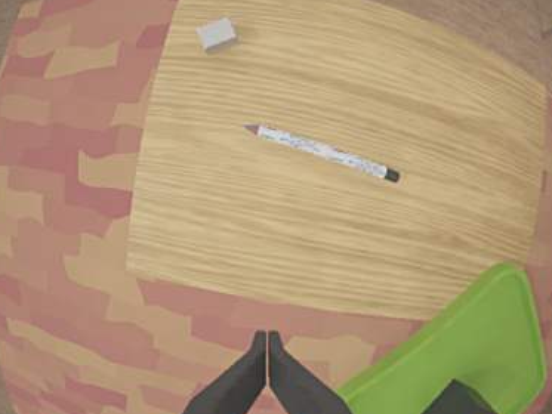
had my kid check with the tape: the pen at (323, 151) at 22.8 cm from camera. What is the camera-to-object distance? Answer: 22.8 cm
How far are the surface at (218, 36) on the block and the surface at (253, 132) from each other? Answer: 8.8 cm
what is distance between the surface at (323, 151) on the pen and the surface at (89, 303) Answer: 26.3 cm
